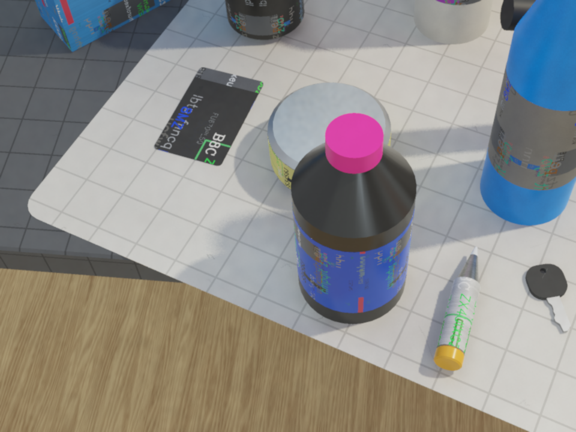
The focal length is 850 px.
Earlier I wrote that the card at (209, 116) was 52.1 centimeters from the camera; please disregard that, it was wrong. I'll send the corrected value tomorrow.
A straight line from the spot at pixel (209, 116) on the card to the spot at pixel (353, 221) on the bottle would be 22.3 centimeters long.
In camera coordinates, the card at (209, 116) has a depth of 63.9 centimeters.
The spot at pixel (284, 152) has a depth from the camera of 57.2 centimeters.
